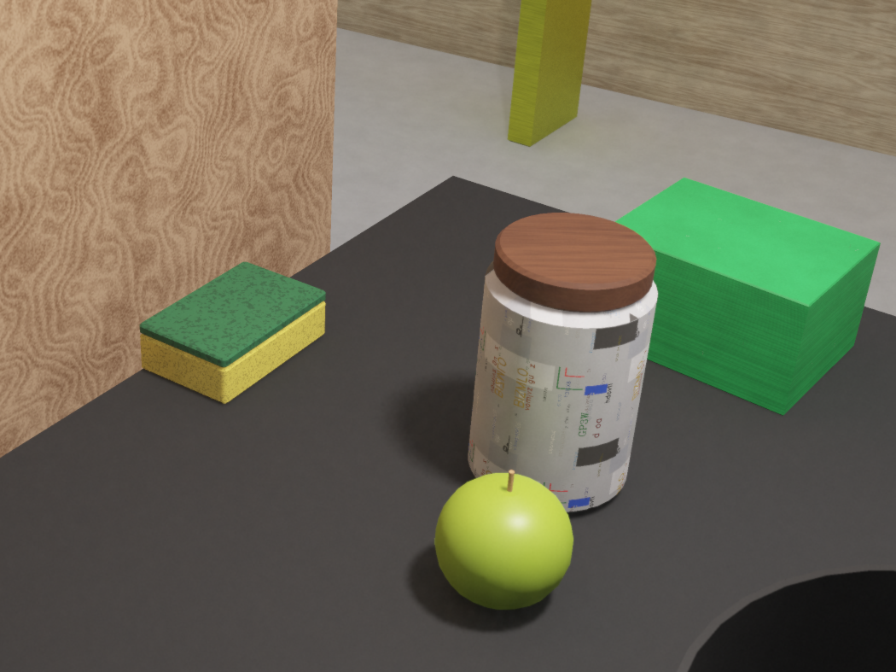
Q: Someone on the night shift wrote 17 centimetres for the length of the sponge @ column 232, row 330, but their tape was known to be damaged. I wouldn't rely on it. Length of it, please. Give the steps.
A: Distance from the camera ≈ 78.5 cm
Edge pixels: (161, 376), (311, 286)
Span in pixels = √((311 − 161)² + (376 − 286)²) = 175 px
Focal length ≈ 1380 px
Physical span = distance from the camera × span in pixels ÷ focal length = 78.5 × 175 ÷ 1380 = 10.0 cm
